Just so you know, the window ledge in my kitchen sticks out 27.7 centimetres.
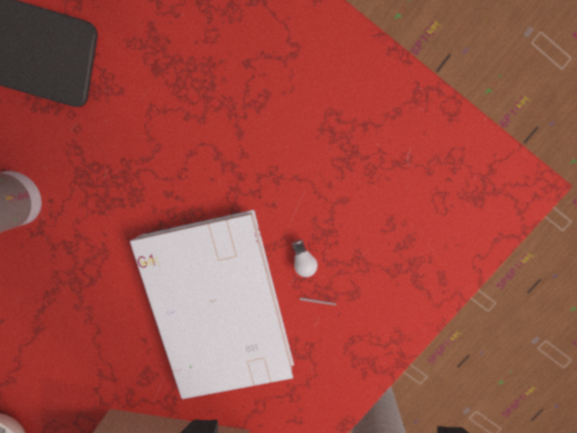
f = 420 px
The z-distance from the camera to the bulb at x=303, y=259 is 40.5 centimetres.
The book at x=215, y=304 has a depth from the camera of 41.3 centimetres.
